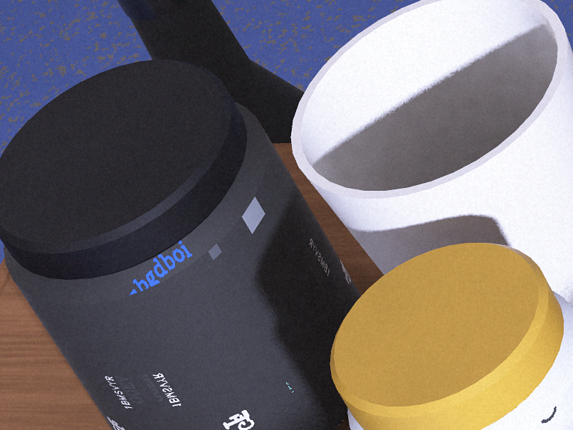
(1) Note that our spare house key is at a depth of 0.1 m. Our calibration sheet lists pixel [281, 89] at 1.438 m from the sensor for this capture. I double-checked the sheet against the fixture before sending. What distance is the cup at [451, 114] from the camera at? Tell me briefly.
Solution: It's 1.137 m away.
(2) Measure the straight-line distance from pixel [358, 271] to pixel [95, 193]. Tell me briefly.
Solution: Straight line: 0.129 m.
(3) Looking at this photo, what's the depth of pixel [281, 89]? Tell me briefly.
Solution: 1.438 m.
